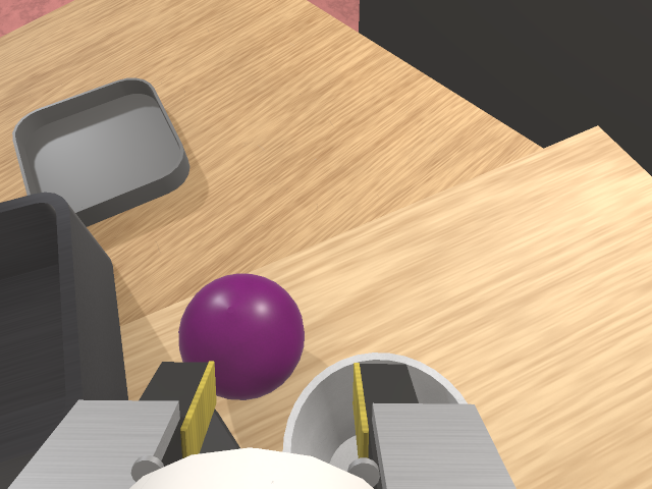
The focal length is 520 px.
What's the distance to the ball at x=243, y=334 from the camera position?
Approximately 24.5cm.
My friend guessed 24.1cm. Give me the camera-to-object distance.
The ball at x=243, y=334 sits about 24.5cm away.
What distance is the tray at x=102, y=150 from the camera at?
39.4cm from the camera.
